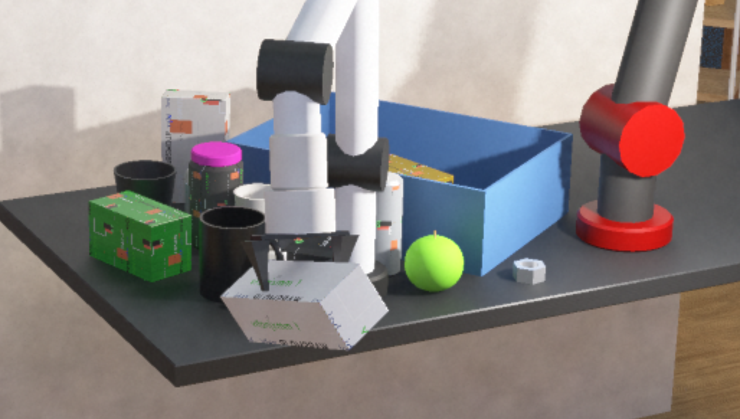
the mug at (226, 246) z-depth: 269 centimetres
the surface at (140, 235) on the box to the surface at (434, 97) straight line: 90 centimetres
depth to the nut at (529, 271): 281 centimetres
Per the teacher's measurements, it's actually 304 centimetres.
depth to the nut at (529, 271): 304 centimetres
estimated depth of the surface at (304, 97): 257 centimetres
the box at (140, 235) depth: 301 centimetres
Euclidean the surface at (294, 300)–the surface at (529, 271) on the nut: 61 centimetres
